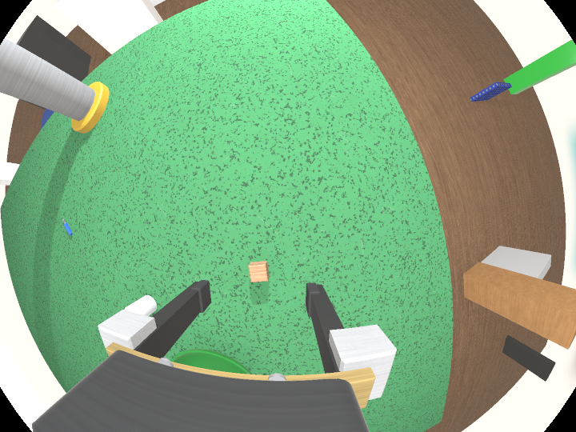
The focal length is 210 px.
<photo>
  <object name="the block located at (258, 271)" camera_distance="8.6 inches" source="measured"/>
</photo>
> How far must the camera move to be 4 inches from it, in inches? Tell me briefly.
That would be 4.6 inches.
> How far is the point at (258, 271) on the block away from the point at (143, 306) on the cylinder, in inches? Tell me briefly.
Straight line: 6.7 inches.
